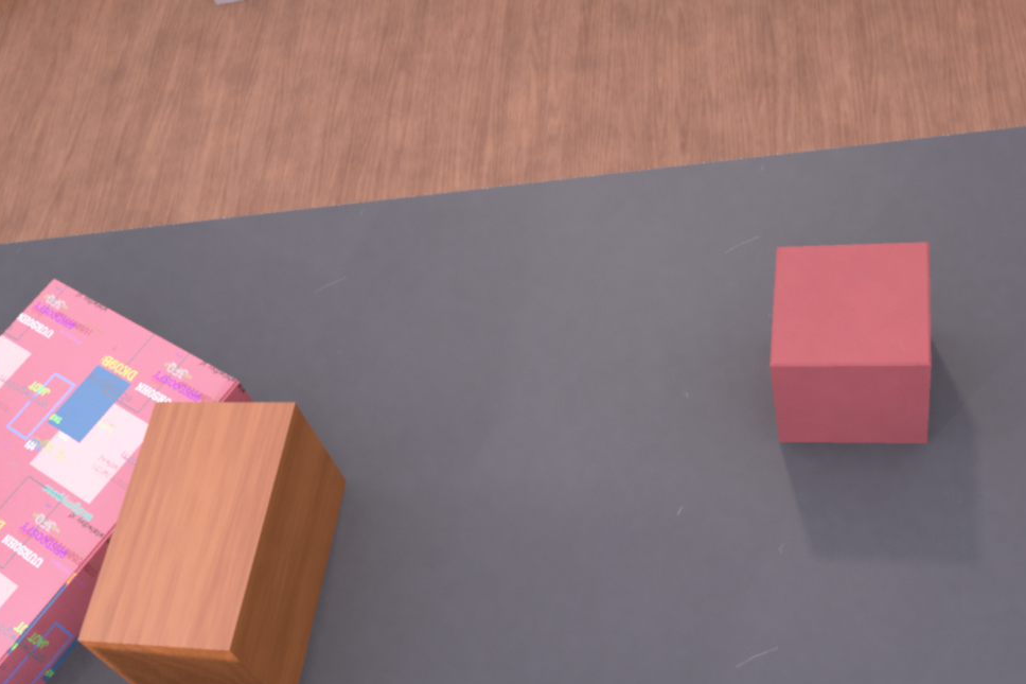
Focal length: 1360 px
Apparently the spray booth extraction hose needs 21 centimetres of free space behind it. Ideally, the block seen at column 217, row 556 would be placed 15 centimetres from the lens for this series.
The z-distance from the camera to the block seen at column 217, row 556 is 47 centimetres.
